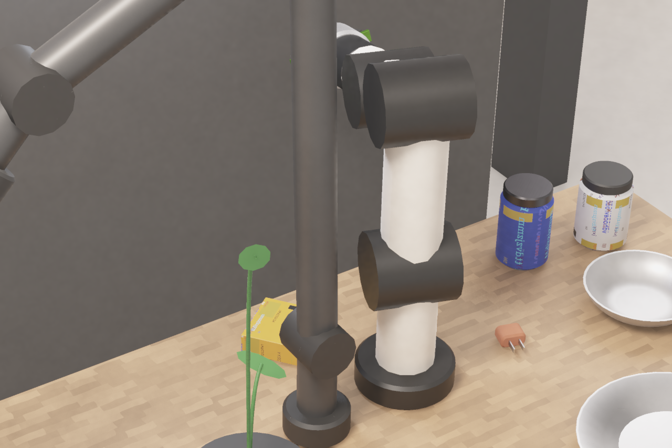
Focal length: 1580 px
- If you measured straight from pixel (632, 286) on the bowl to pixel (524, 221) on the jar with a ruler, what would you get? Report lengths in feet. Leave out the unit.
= 0.5
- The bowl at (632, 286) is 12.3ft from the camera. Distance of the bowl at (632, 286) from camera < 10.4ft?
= no
